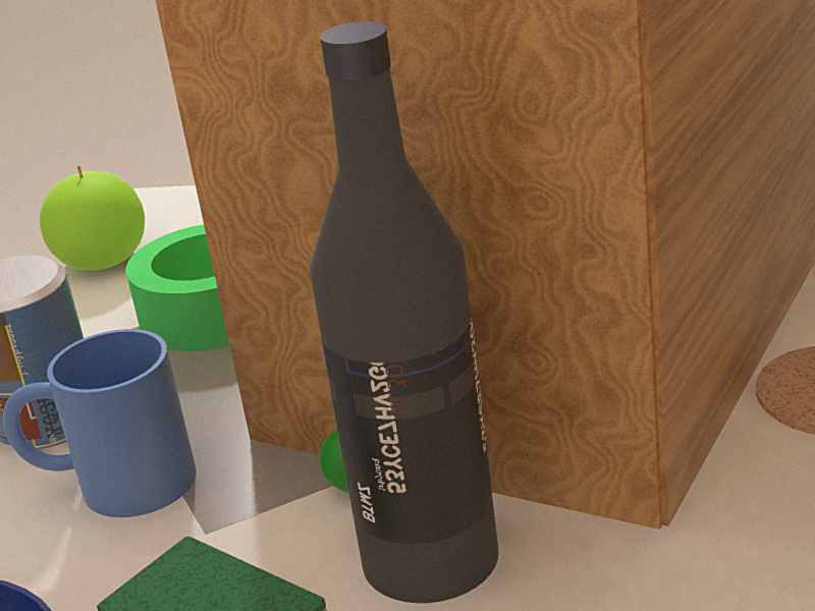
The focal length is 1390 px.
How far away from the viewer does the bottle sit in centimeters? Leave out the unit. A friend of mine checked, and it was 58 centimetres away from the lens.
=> 58
